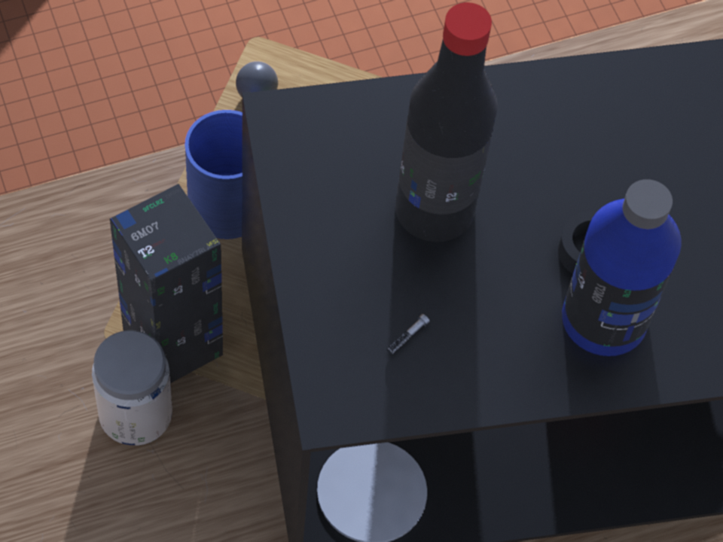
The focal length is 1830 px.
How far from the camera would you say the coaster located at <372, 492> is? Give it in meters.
1.52 metres
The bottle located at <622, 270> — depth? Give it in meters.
1.21 metres
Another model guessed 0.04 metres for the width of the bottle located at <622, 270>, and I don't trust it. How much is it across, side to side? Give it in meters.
0.06 metres
